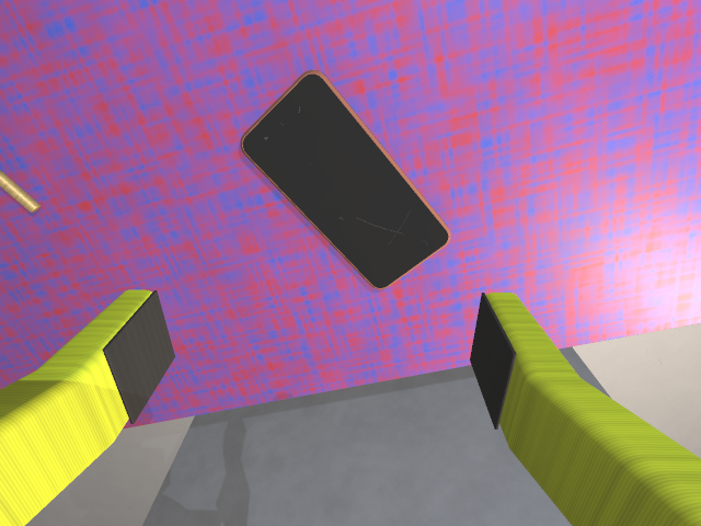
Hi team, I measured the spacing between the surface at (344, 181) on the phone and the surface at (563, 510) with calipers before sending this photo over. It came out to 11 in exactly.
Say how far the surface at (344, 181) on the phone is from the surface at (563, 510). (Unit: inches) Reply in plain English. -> The distance from the surface at (344, 181) on the phone to the surface at (563, 510) is 11 in.
